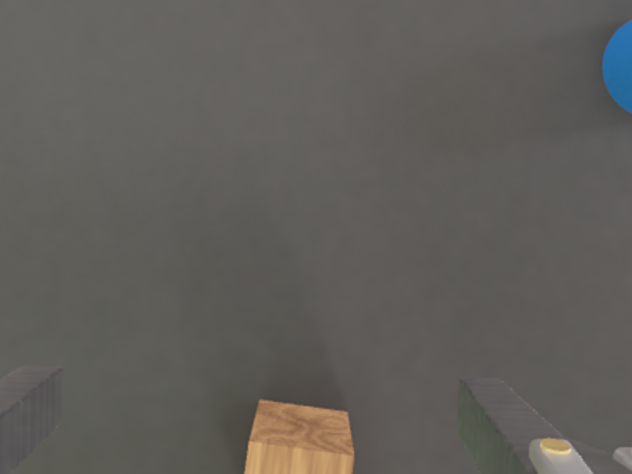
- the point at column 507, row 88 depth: 0.16m.
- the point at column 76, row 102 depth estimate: 0.16m.
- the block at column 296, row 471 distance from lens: 0.14m.
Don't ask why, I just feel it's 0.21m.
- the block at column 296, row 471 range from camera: 0.14m.
